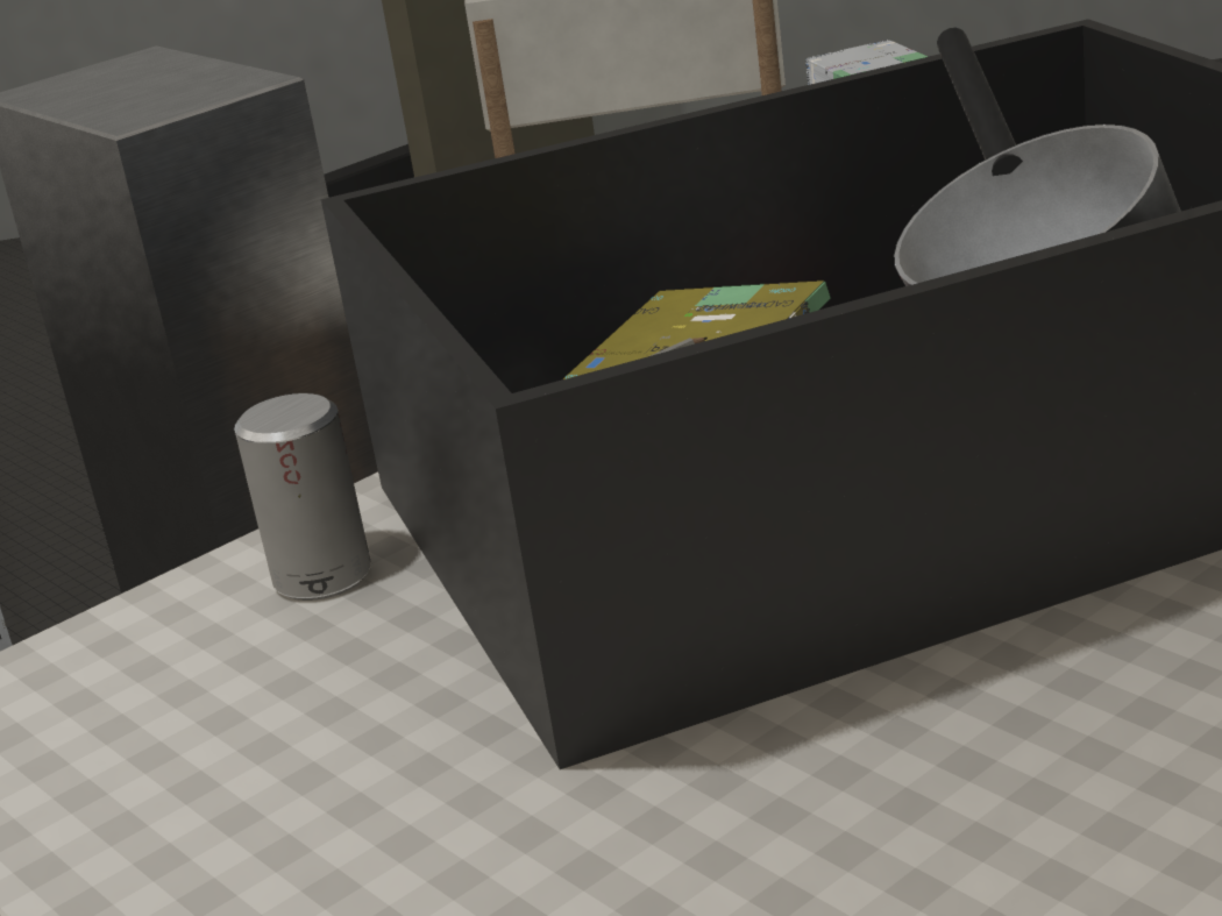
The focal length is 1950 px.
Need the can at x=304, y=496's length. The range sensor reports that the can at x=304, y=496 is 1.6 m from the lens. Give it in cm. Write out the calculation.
Distance from the camera = 160.0 cm (from the question)
Opposite edges: (280, 396), (328, 597)
Span in pixels = sqrt((328 - 280)^2 + (597 - 396)^2) = 207 px
Actual span = distance from the camera * span in pixels / focal length = 160.0 * 207 / 1950 = 17.0 cm
